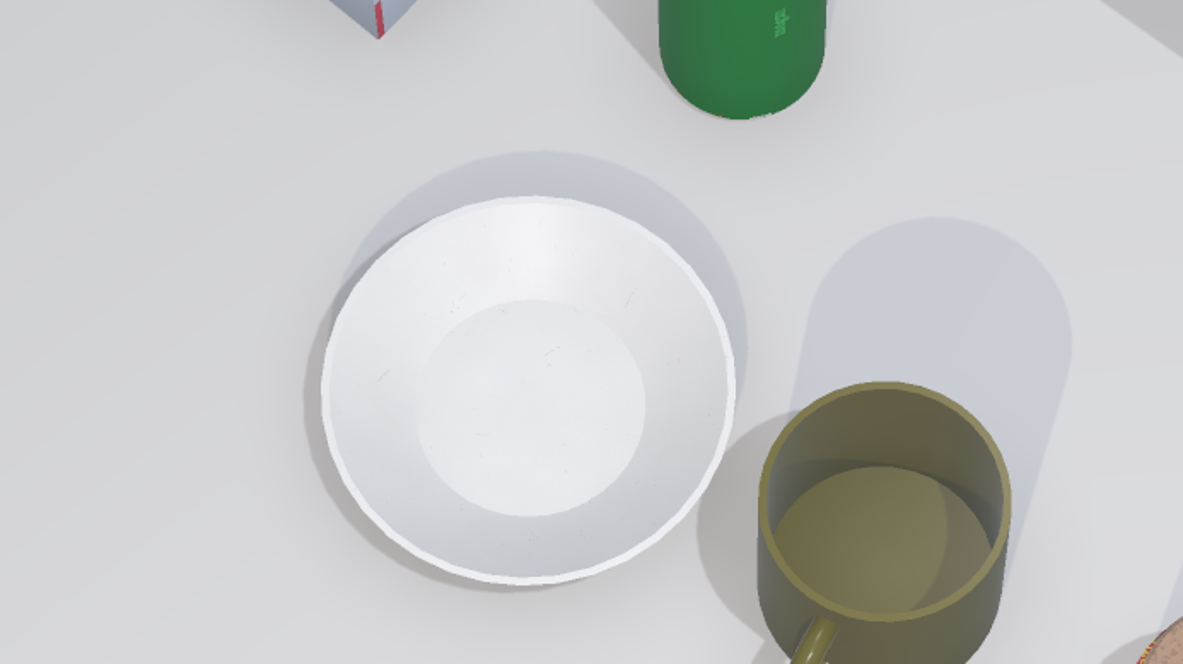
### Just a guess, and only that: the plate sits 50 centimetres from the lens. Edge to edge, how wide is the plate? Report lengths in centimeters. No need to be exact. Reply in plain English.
The span of the plate from edge to edge is 15 centimetres.

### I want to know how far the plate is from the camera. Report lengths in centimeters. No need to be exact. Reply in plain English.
The depth of the plate is 244 centimetres.

